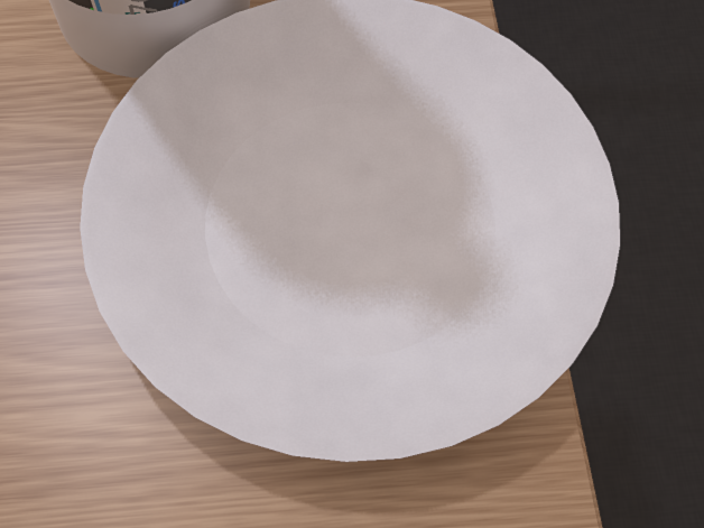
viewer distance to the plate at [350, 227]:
34.9cm.
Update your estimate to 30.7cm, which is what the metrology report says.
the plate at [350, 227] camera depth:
30.7cm.
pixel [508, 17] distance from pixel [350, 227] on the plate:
110.6cm.
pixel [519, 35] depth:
131.1cm.
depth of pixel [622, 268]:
114cm.
